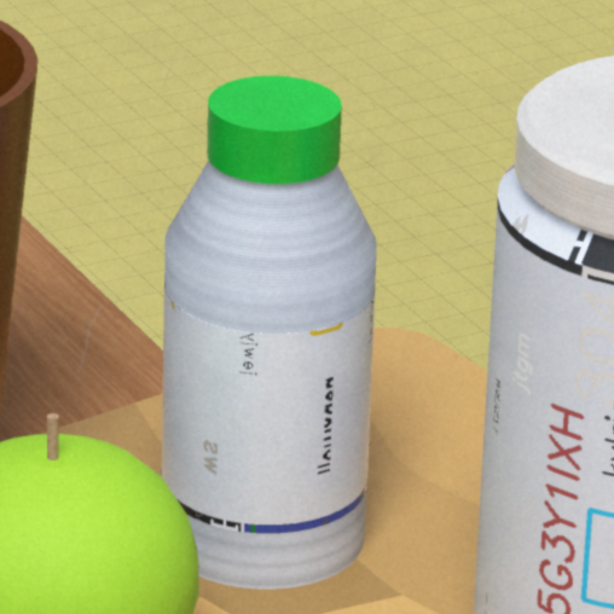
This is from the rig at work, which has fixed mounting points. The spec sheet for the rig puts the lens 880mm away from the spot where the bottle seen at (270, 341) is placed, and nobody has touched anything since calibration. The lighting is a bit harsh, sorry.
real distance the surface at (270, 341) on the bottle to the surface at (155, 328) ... 1585mm
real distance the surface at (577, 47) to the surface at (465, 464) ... 1930mm
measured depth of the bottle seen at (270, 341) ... 880mm
